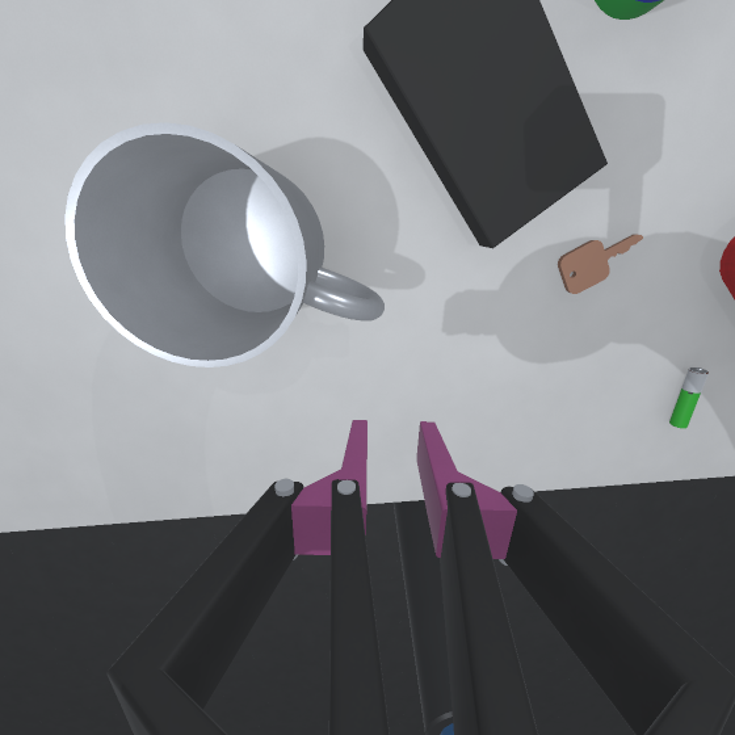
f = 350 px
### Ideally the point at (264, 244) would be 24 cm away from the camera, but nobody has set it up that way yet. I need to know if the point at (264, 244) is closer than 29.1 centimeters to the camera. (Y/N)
Y

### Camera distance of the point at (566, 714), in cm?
173.7 centimeters

